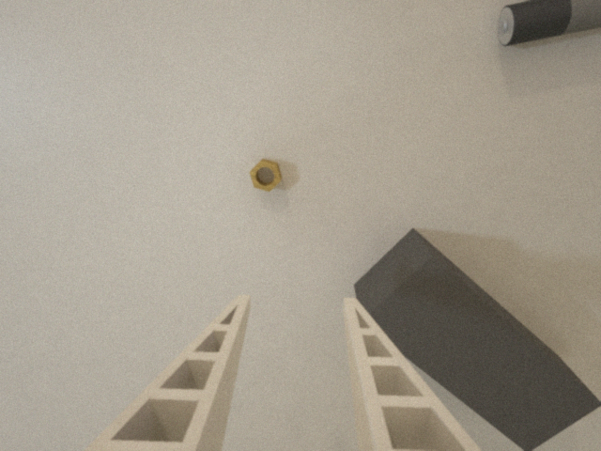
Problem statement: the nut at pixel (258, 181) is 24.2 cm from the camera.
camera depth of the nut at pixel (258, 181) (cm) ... 24.2
